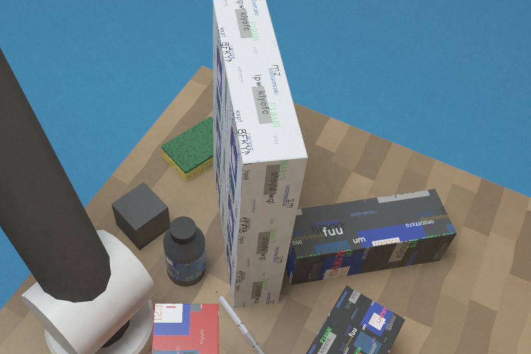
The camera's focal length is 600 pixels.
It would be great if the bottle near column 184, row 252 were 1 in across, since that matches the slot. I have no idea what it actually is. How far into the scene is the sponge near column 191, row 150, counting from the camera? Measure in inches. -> 33.2
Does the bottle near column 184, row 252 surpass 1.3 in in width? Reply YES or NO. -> YES
